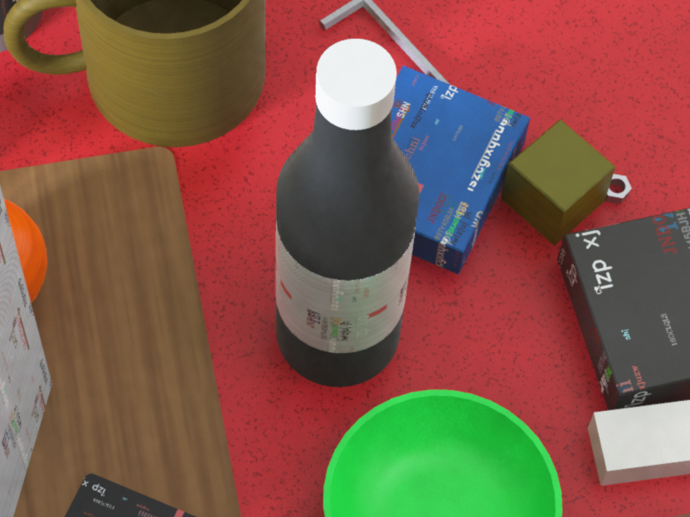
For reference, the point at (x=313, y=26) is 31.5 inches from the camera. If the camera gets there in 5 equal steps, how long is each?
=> It works out to 6.3 inches.
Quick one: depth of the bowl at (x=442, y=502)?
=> The depth is 27.7 inches.
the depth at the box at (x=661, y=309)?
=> Depth: 28.4 inches.
